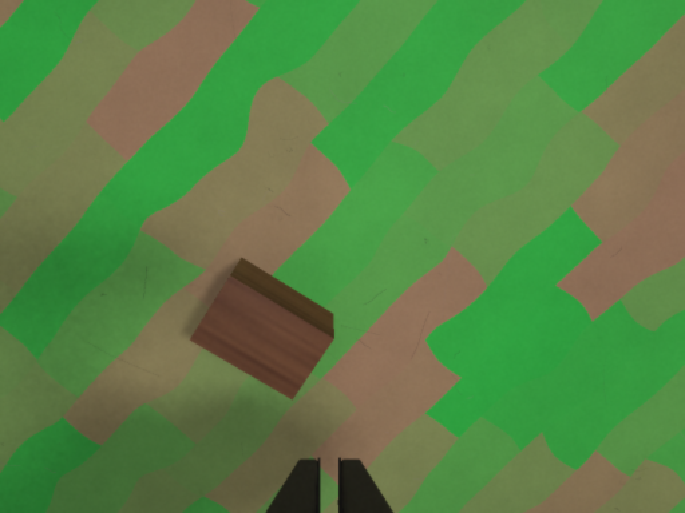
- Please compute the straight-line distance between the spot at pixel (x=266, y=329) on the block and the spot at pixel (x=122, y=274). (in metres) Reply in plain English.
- The vector from the spot at pixel (x=266, y=329) on the block to the spot at pixel (x=122, y=274) has a length of 0.067 metres.
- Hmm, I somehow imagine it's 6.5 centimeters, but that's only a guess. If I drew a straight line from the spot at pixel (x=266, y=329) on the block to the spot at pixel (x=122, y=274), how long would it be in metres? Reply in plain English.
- Between the spot at pixel (x=266, y=329) on the block and the spot at pixel (x=122, y=274), the distance is 0.067 metres.
